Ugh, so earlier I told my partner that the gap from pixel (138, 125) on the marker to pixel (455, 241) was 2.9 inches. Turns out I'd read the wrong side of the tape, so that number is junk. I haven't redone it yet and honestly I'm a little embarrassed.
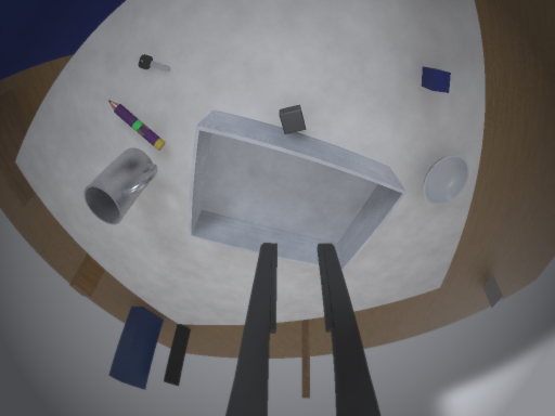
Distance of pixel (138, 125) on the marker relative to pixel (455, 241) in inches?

24.8

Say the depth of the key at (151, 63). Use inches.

7.8

